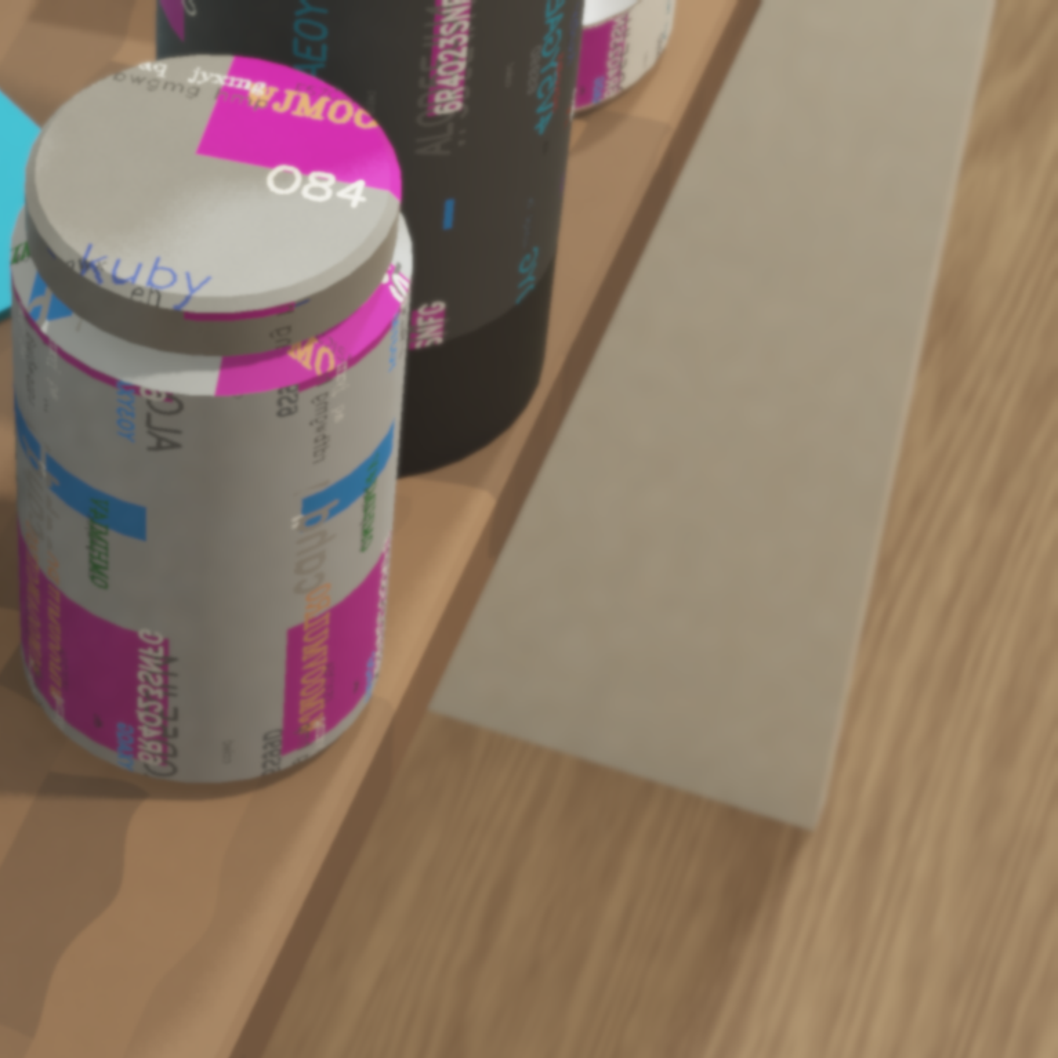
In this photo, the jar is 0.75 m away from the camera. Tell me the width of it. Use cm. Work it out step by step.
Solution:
Distance: about 75.0 cm (given)
Opposite edges: (14, 419), (399, 419)
Size in the image = 399 - 14 = 385 px
Focal length: about 3940 px
Physical size = distance * size in the image / focal length = 75.0 * 385 / 3940 = 7.3 cm
